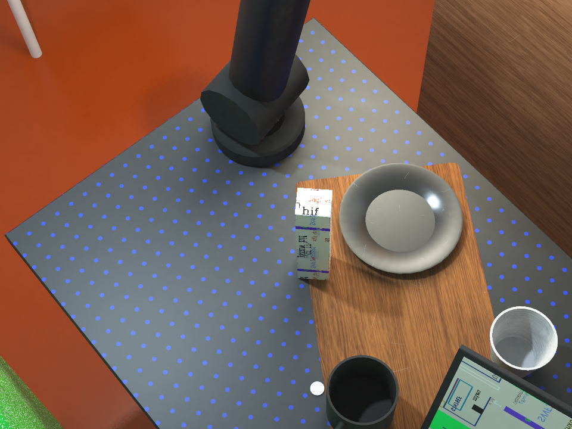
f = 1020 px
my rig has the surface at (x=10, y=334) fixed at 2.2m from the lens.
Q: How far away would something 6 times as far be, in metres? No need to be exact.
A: 13.2m
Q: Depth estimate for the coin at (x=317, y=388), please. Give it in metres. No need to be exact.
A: 1.3m
